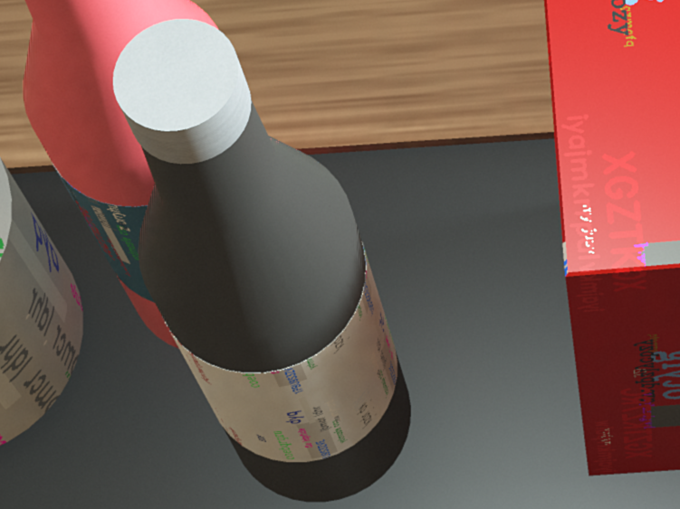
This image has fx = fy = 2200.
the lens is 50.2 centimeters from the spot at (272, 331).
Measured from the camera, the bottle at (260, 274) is 48.9 centimeters away.
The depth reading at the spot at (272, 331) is 50.2 centimeters.
